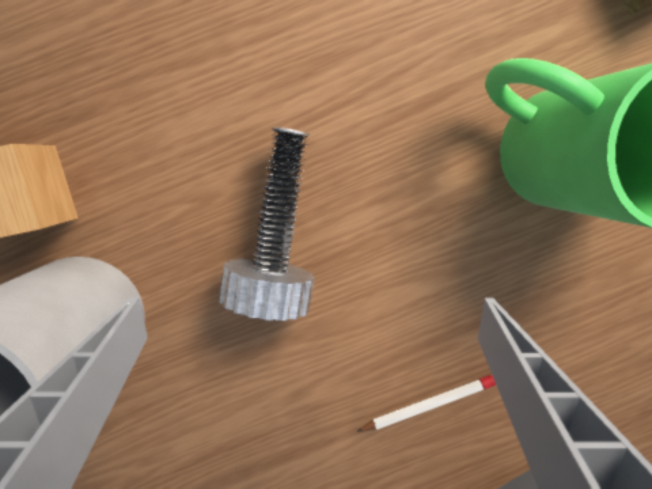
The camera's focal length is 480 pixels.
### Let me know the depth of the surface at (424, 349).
11.5 inches

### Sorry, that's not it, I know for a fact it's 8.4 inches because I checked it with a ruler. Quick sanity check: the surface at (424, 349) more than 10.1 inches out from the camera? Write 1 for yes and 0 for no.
0

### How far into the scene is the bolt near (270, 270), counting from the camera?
7 inches

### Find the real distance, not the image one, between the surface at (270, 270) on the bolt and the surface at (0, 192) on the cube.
3.7 inches

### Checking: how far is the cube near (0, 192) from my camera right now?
6.4 inches

